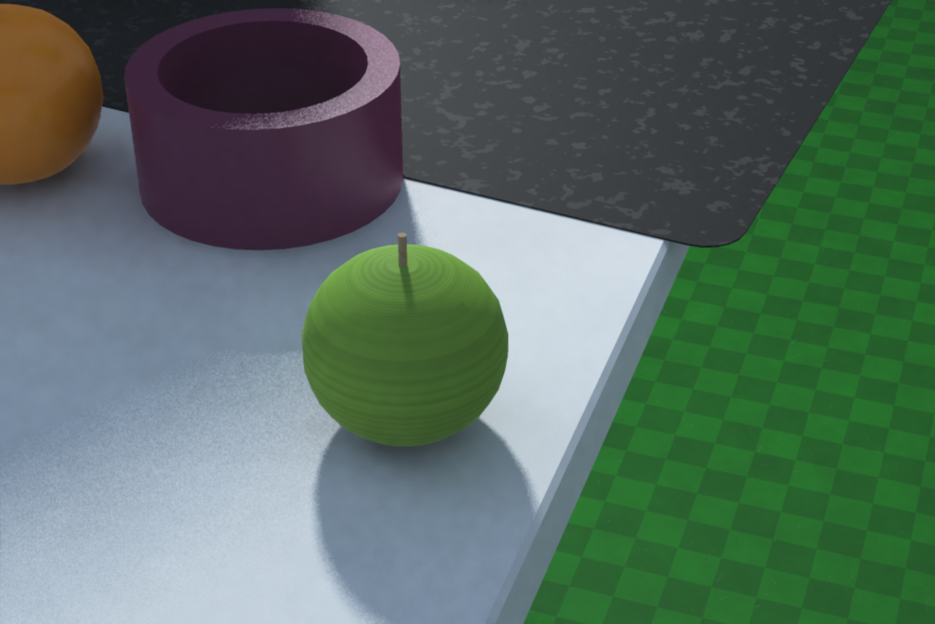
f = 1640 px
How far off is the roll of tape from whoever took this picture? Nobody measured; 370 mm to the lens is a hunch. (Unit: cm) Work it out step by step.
Actual span ≈ 9.6 cm
Edges: (132, 136), (401, 121)
Apparent span = √((401 - 132)² + (136 - 121)²) = 269 px
Distance from the camera = focal length · actual span / apparent span = 1640 · 9.6 / 269 = 58.5 cm
